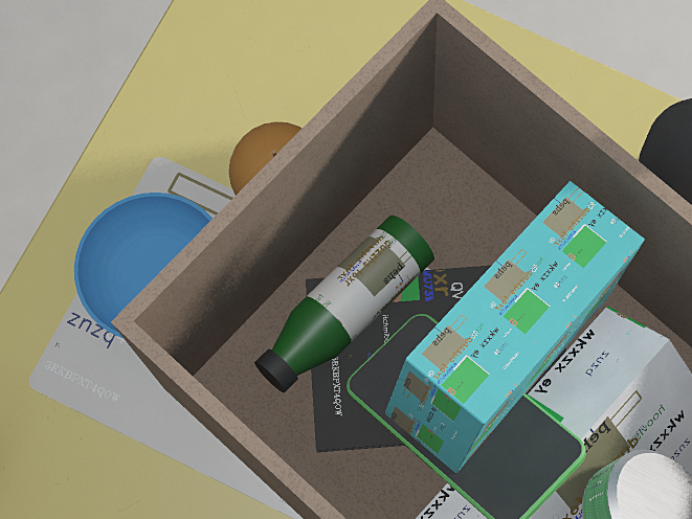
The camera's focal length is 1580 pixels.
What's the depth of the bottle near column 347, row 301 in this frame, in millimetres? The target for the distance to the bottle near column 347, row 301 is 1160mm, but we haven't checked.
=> 1104mm
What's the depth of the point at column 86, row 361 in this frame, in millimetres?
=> 1205mm
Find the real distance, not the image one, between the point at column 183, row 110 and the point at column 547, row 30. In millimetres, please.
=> 806mm
